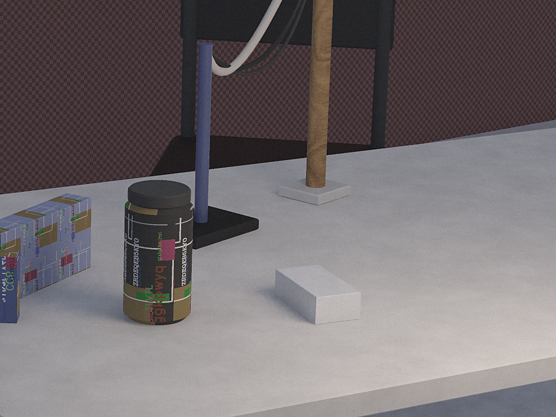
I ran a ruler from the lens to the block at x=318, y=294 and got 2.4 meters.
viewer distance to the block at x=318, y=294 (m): 2.4
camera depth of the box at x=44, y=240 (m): 2.47
